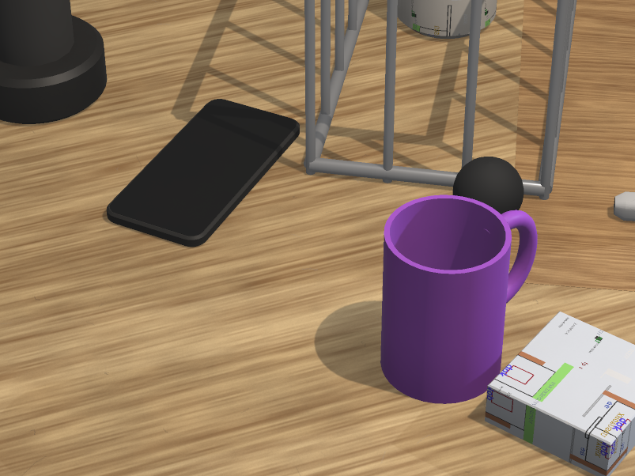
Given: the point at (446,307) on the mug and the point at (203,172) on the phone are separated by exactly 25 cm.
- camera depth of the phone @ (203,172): 109 cm.
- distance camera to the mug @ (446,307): 90 cm.
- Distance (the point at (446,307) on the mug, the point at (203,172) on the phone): 25 cm.
